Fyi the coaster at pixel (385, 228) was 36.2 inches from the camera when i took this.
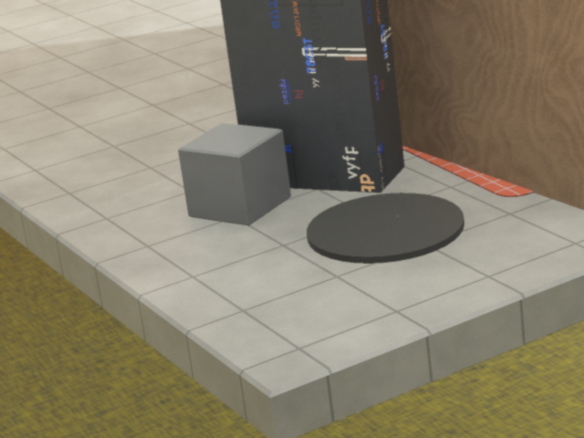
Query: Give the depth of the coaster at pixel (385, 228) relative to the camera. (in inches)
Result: 36.2
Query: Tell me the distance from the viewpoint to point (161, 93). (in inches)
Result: 47.5
